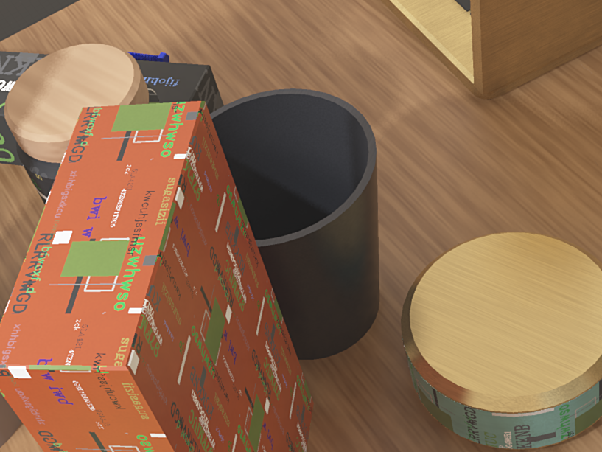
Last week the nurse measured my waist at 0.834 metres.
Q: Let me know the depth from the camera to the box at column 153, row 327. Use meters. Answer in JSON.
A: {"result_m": 0.292}
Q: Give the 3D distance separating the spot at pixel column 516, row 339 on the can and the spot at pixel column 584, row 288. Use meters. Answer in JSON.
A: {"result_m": 0.034}
